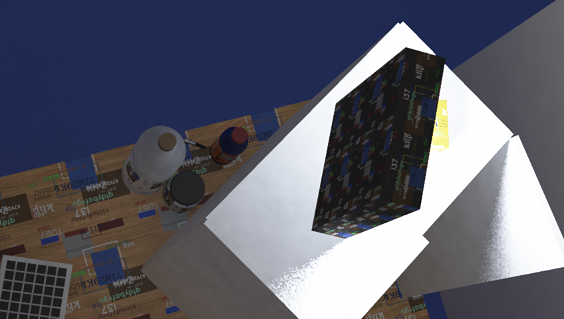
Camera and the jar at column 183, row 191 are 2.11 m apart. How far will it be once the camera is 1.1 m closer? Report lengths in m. 1.01 m.
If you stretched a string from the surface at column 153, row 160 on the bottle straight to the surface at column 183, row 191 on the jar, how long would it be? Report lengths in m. 0.18 m.
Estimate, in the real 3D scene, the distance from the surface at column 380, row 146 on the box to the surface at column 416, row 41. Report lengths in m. 0.36 m.
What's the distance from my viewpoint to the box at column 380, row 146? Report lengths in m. 1.32 m.
